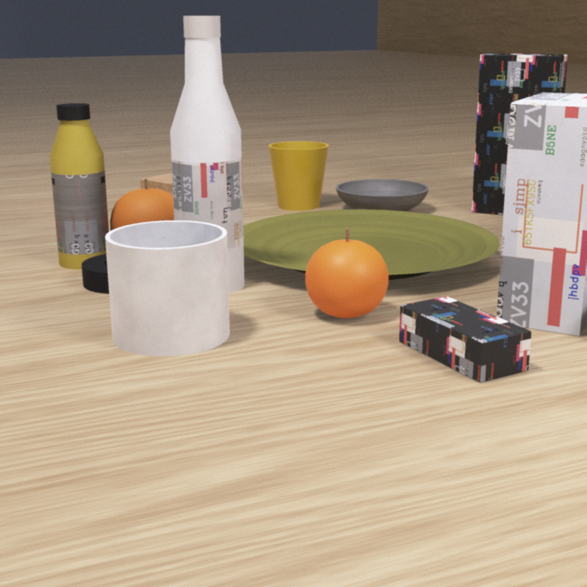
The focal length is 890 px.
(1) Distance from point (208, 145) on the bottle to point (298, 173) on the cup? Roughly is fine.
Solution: Approximately 36 centimeters.
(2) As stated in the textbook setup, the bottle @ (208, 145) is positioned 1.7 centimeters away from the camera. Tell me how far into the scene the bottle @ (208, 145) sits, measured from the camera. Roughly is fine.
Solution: It looks closer to 73 centimeters, so I'd double-check that 1.7 centimeters.
